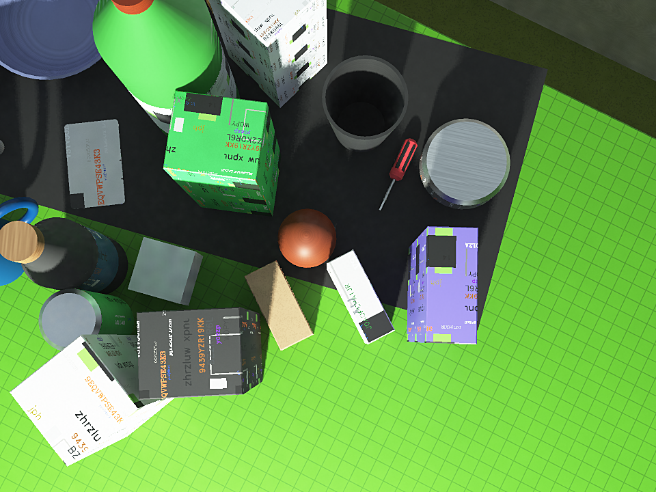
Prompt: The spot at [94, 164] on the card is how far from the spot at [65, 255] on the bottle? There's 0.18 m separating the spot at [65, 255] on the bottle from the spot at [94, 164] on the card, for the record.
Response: 0.18 m.

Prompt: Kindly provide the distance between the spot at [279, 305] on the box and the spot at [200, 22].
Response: 0.26 m.

